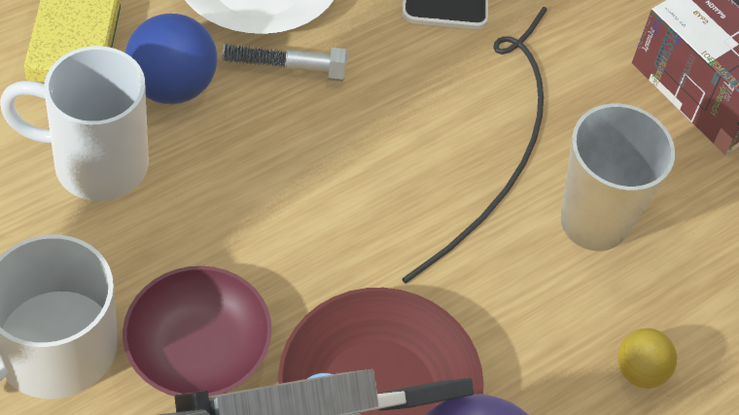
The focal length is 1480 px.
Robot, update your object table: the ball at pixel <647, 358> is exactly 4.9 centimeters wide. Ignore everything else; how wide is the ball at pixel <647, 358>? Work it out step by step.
Actual span: about 4.9 cm (given)
Answer: 4.9 cm
